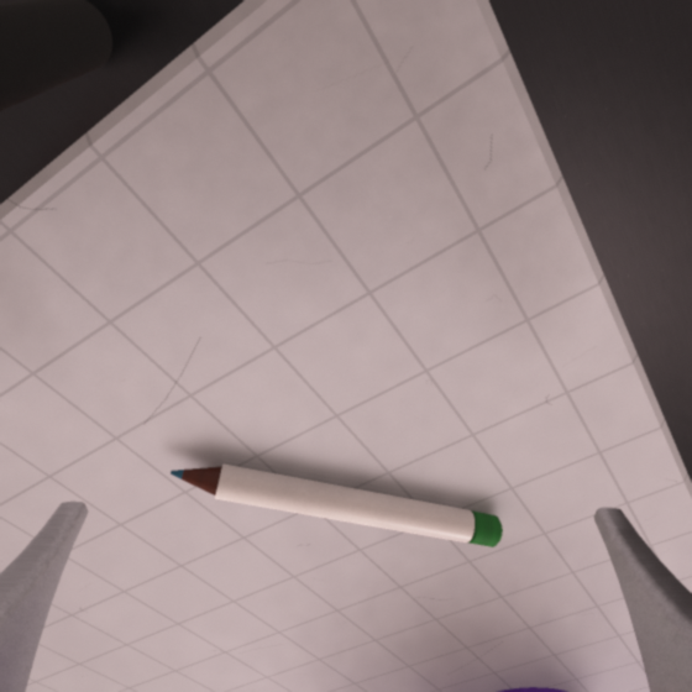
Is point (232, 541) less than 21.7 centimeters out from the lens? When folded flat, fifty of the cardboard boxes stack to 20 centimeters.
Yes.
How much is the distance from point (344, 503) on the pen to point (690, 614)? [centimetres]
7.9
